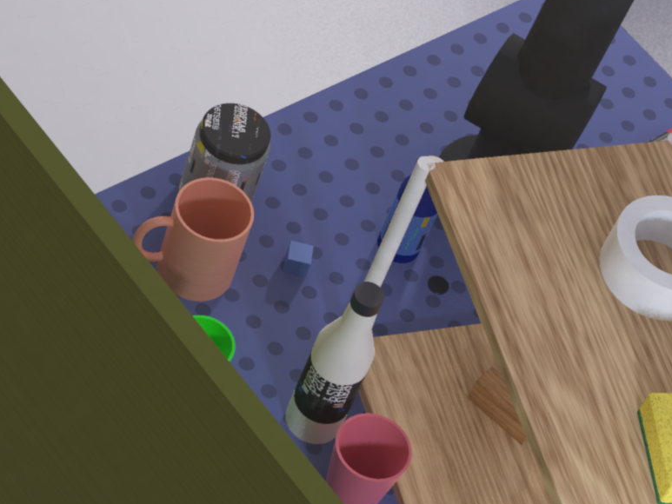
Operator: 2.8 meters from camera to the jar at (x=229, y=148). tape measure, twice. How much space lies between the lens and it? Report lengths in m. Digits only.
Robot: 2.8
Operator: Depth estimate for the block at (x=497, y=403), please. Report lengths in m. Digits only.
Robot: 2.78
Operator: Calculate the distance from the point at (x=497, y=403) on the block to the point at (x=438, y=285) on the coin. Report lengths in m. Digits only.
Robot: 0.24
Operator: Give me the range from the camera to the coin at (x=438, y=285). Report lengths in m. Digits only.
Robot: 2.94
